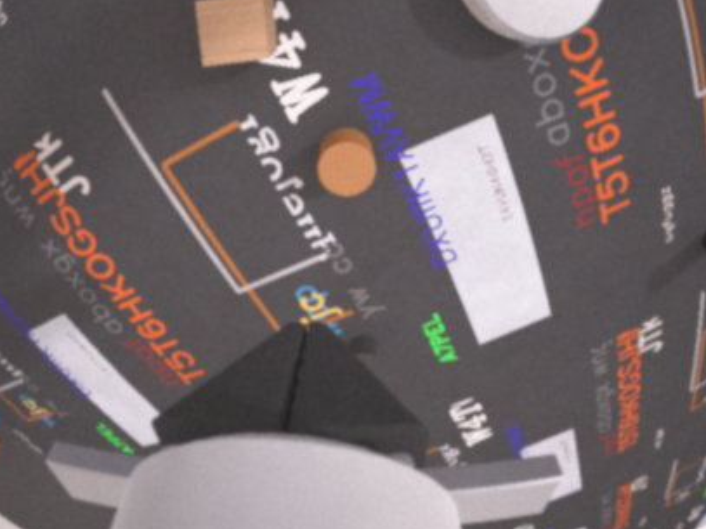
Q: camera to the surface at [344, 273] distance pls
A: Roughly 0.332 m.
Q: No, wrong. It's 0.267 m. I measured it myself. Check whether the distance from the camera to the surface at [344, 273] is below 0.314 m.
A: yes
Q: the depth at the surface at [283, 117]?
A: Depth: 0.215 m.
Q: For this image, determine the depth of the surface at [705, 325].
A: Depth: 0.312 m.
